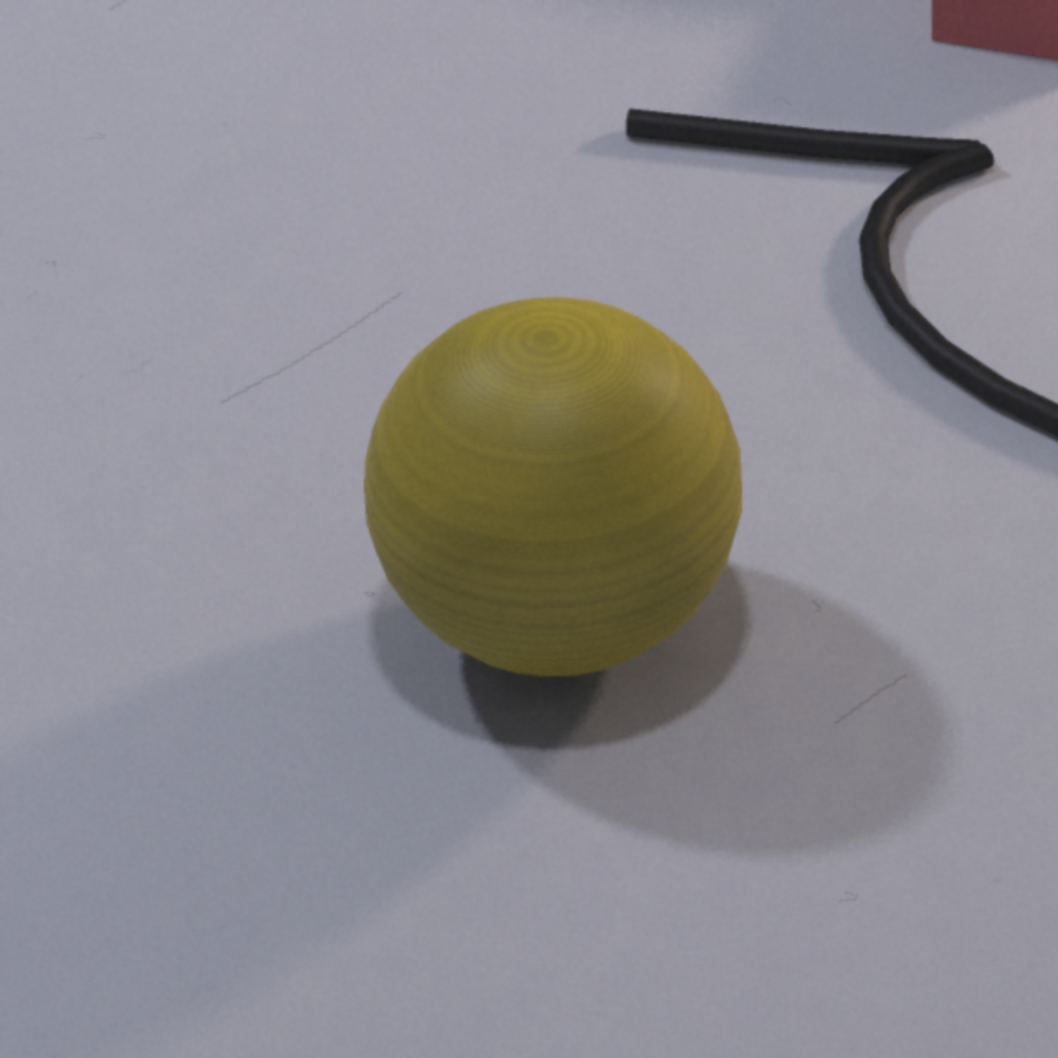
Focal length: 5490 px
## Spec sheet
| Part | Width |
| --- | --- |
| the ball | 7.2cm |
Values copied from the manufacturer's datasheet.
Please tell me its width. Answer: 7.2cm
